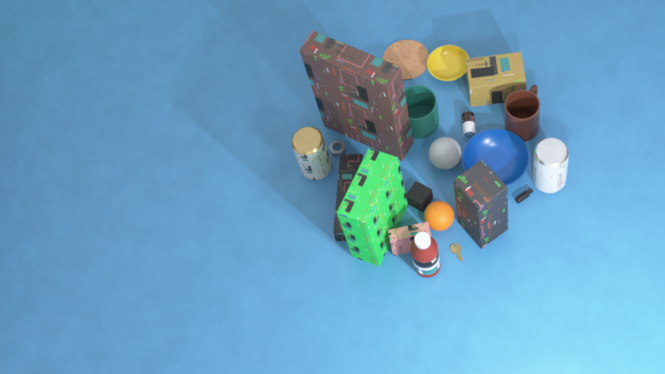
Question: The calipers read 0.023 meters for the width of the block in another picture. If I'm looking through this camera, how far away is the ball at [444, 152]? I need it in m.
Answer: 2.08

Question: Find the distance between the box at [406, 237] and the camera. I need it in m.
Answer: 2

